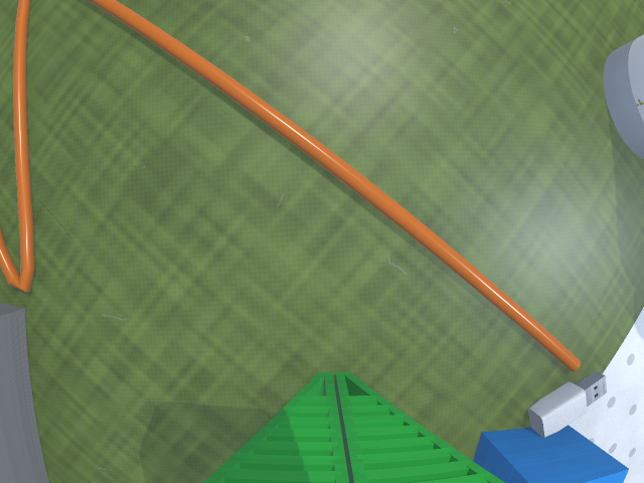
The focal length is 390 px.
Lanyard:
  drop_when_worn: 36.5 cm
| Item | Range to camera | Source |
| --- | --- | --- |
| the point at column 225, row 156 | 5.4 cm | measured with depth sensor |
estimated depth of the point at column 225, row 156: 5.4 cm.
